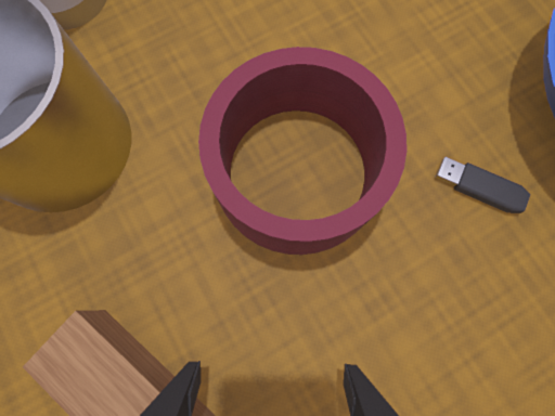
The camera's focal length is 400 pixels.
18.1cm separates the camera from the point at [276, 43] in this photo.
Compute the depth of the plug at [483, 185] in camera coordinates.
15.9cm.
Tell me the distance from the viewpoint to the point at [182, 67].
17.8cm.
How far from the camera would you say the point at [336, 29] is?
18.3cm.
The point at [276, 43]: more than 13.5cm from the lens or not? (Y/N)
Y.
